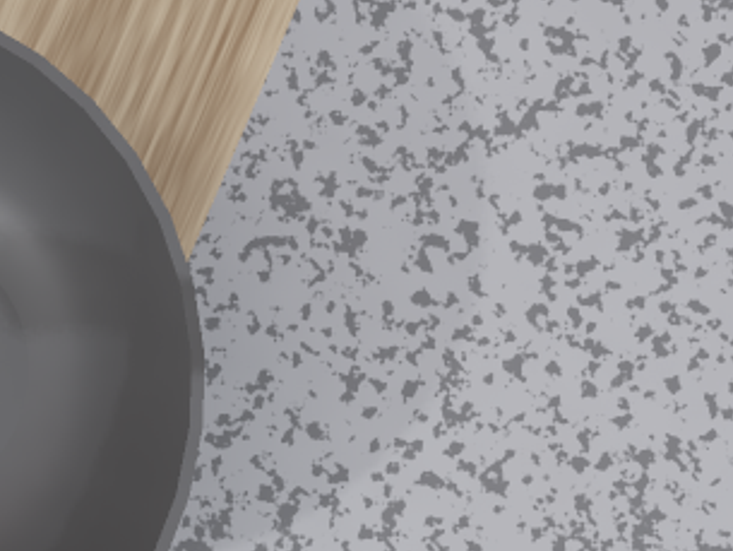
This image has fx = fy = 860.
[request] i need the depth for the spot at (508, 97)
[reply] 25.7 centimeters
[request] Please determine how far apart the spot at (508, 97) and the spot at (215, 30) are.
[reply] 8.8 centimeters
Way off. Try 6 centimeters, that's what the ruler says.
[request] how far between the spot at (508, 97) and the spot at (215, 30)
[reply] 6 centimeters
